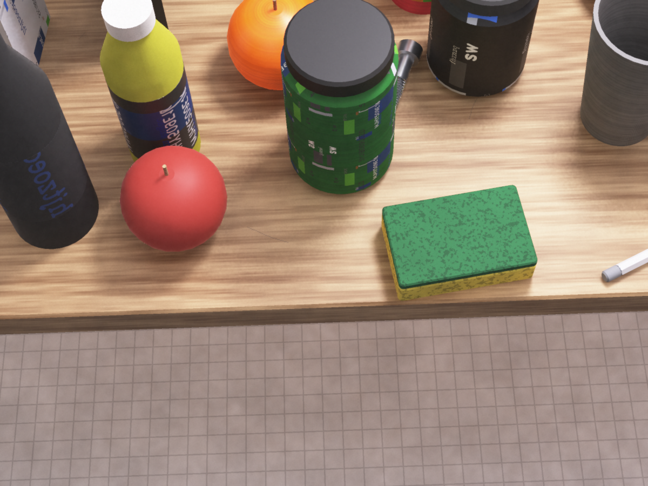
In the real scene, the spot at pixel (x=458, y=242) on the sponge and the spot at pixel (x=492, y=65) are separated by 13 cm, point to point.
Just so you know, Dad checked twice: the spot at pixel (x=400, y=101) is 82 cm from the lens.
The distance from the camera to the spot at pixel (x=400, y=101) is 82 cm.
